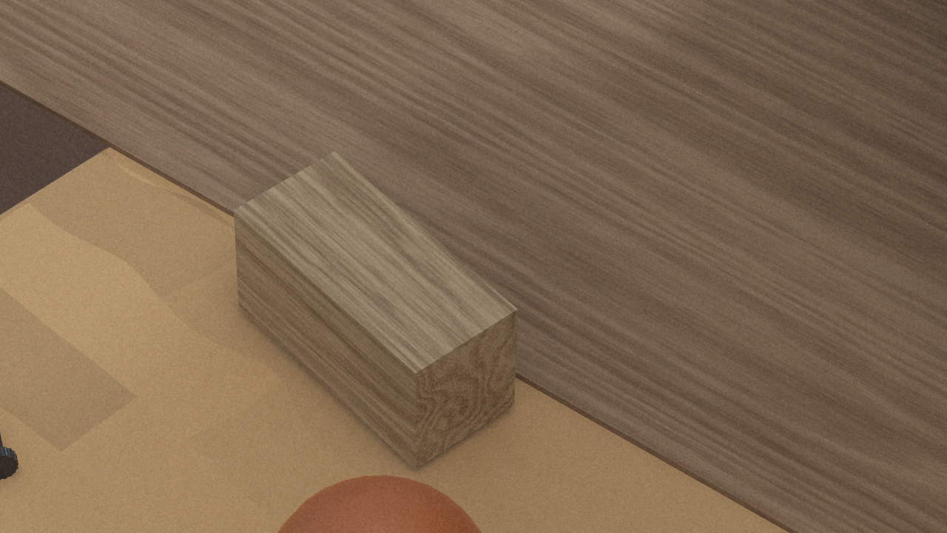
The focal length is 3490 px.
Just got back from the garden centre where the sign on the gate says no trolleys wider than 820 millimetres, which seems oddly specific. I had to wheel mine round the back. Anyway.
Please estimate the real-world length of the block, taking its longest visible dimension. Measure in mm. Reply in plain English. Roughly 84 millimetres at its longest.
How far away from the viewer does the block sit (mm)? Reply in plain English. Its depth is about 878 millimetres.
